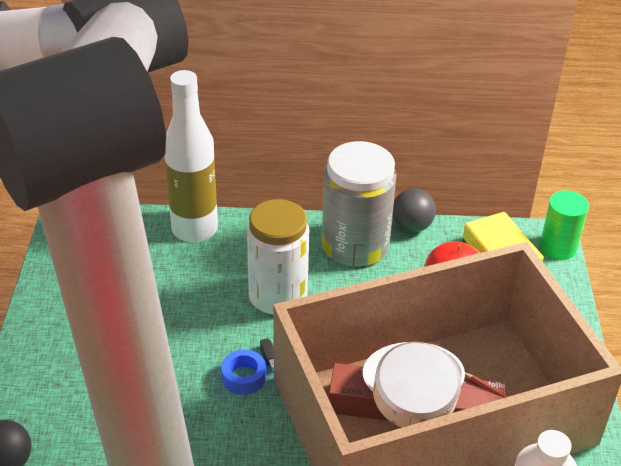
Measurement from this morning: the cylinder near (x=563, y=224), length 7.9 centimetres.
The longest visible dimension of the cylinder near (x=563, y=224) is 7.9 centimetres.
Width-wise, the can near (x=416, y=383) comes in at 7.9 centimetres.
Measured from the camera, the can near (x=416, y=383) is 91.4 centimetres away.
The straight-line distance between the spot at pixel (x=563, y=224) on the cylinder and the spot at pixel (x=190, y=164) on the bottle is 41.5 centimetres.
